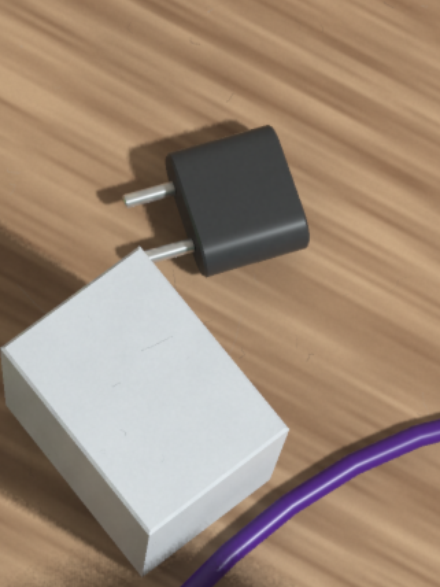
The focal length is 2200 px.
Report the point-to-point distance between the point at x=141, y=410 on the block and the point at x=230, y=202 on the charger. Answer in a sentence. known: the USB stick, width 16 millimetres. In the real scene, the point at x=141, y=410 on the block and the point at x=230, y=202 on the charger are separated by 92 millimetres, point to point.
